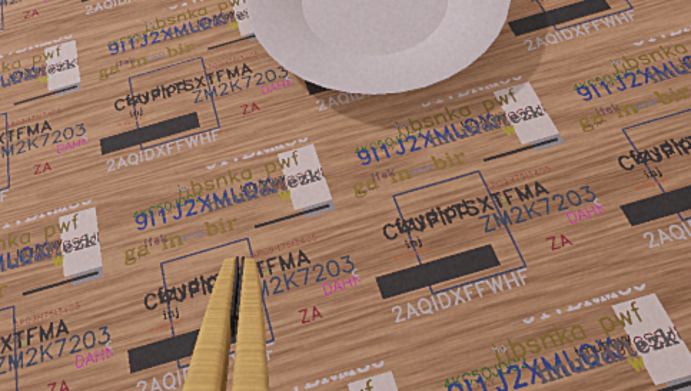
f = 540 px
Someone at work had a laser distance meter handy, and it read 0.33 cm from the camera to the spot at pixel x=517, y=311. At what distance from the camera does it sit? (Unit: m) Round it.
0.33 cm can't be right. It looks like about 0.33 m.
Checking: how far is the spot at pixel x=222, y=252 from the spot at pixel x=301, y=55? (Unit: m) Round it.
Roughly 0.16 m
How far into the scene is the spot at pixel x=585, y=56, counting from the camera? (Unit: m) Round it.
Roughly 0.4 m
